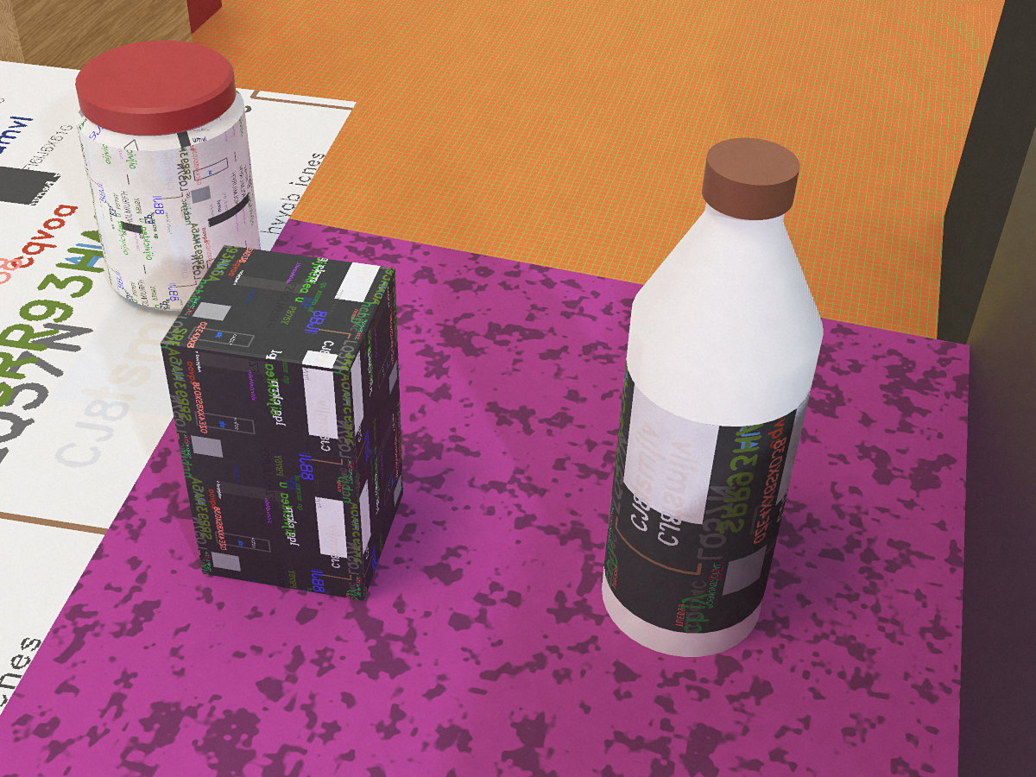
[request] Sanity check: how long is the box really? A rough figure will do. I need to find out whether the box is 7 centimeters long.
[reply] About 14 centimeters.
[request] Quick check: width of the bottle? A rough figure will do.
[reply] Looks like 7 centimeters.
